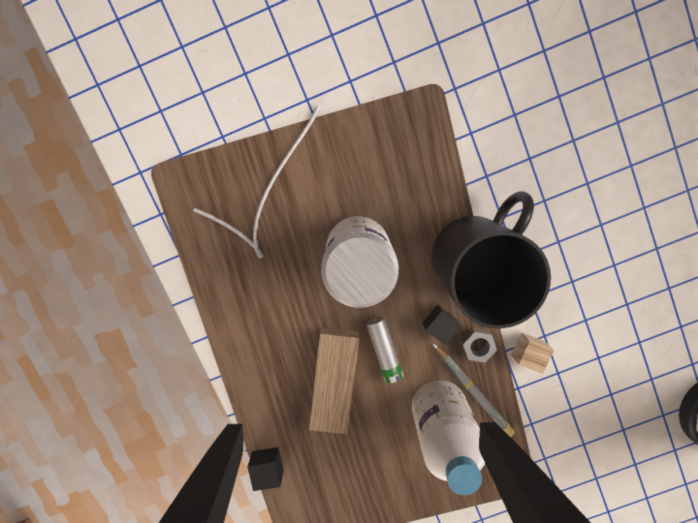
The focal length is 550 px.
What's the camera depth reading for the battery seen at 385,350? 58.2 centimetres
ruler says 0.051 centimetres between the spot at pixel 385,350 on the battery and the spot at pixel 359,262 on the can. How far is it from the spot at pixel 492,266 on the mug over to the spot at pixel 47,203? 118.1 centimetres
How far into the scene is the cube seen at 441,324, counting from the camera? 57 centimetres
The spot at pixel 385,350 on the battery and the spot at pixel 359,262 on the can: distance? It looks closer to 15.7 centimetres, so I'd double-check that 0.051 centimetres.
